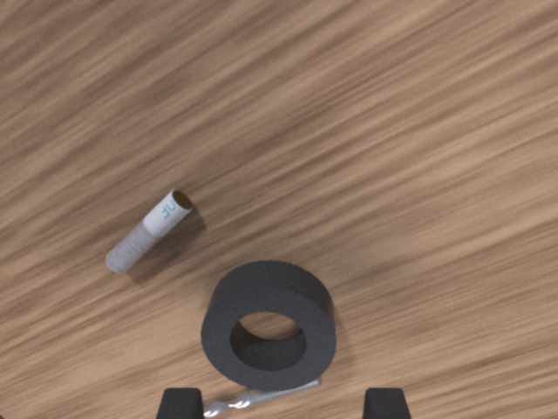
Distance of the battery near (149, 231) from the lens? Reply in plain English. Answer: Along the camera's viewing axis, the battery near (149, 231) is 16.4 centimeters out.
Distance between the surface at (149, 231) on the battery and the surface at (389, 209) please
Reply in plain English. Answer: The Euclidean distance from the surface at (149, 231) on the battery to the surface at (389, 209) measures 9.4 centimeters.
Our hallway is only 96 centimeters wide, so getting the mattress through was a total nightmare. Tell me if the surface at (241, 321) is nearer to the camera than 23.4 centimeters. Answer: Yes.
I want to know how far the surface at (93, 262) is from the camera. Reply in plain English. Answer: Relative to the camera, the surface at (93, 262) sits at a depth of 18.5 centimeters.
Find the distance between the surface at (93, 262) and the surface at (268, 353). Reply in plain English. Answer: The vector from the surface at (93, 262) to the surface at (268, 353) has a length of 8.7 centimeters.
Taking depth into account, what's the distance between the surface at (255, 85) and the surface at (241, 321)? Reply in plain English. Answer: A string stretched from the surface at (255, 85) to the surface at (241, 321) would measure 10.6 centimeters.
